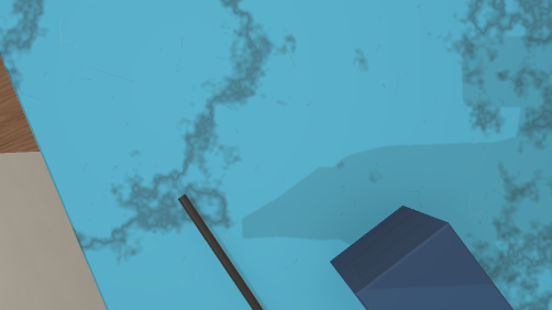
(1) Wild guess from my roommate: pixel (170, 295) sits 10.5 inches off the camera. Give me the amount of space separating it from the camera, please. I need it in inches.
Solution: 8.5 inches
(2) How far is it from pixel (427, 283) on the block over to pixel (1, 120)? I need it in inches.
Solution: 49.1 inches
